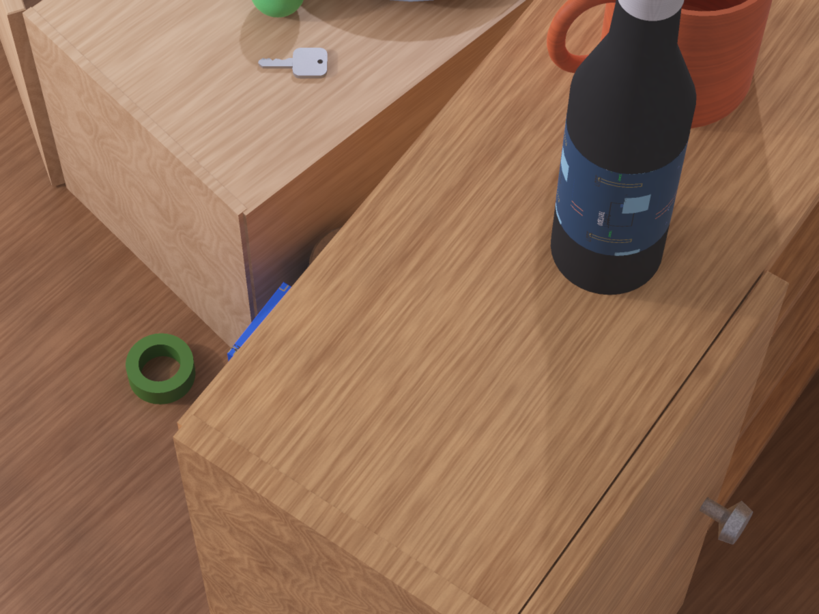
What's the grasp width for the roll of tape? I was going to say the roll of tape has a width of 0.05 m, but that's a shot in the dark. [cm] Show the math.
Distance ≈ 155.5 cm
Edge pixels: (127, 376), (193, 361)
Apparent span = √((193 - 127)² + (376 - 361)²) = 68 px
Focal length ≈ 2050 px
Real span = distance · apparent span / focal length = 155.5 · 68 / 2050 = 5.2 cm
